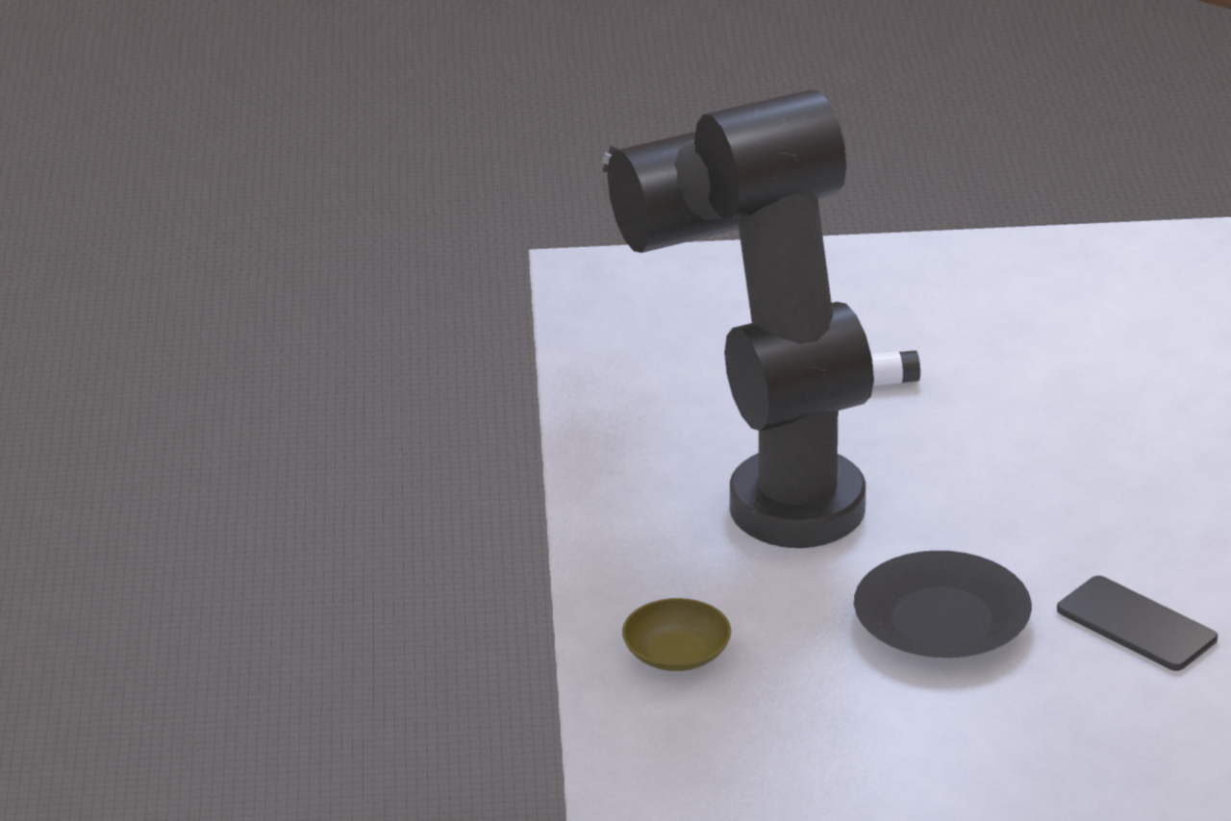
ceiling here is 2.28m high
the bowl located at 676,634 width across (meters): 0.1
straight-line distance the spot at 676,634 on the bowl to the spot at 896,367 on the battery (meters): 0.48
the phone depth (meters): 3.54
